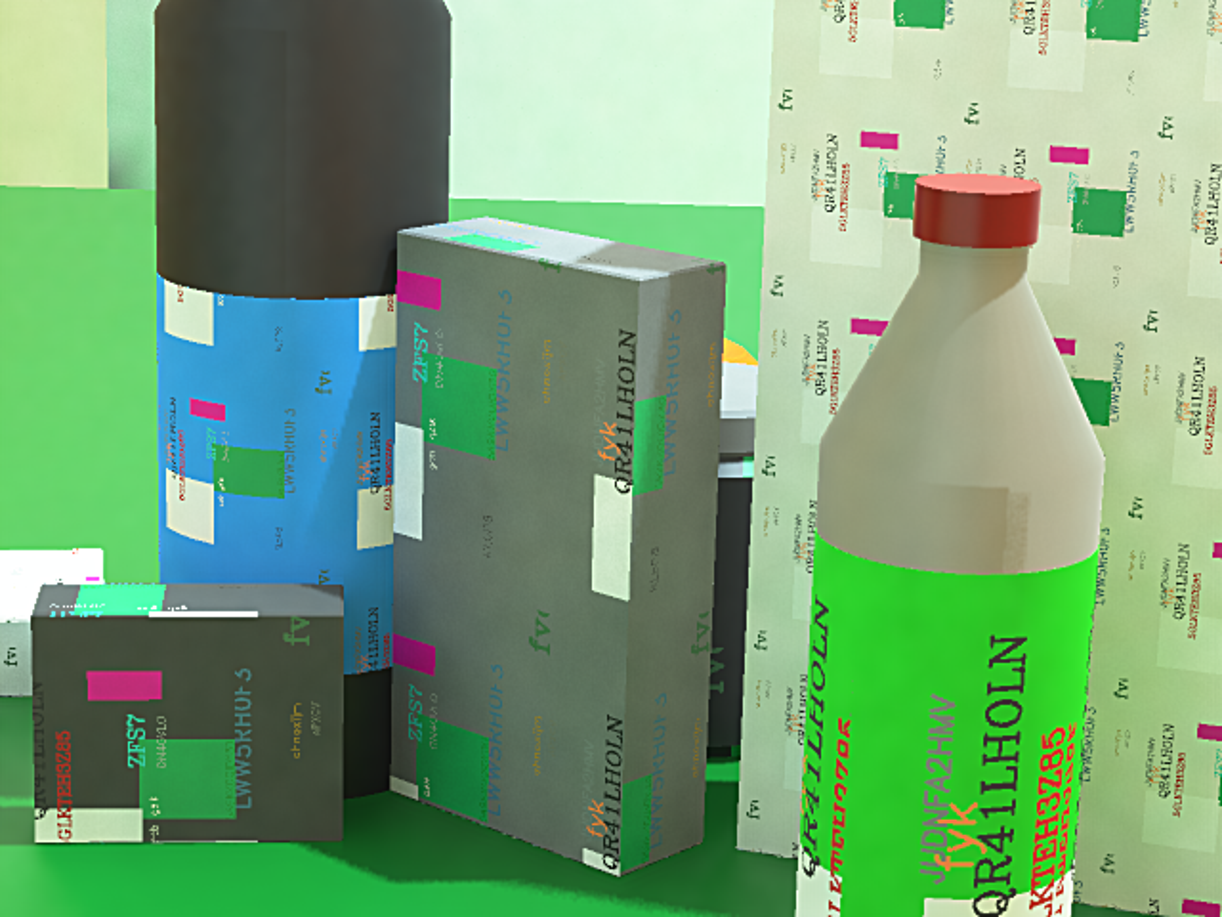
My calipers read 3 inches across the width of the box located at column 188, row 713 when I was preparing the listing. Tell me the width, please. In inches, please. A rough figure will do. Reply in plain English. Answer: In reality, the box located at column 188, row 713 is 3 inches wide.
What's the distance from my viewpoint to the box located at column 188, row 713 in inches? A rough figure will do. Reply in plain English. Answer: The camera sees the box located at column 188, row 713 at a depth of 28 inches.
